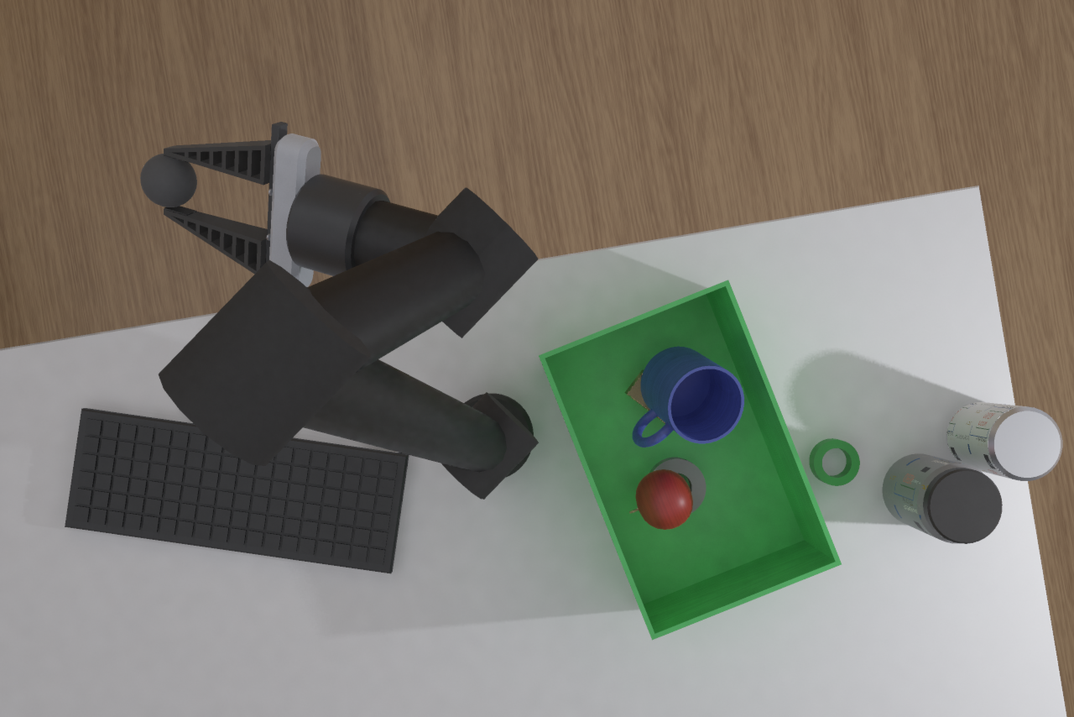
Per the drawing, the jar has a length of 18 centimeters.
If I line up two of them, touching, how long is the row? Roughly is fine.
36 centimeters.
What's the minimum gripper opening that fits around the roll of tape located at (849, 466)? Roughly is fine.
7 centimeters.
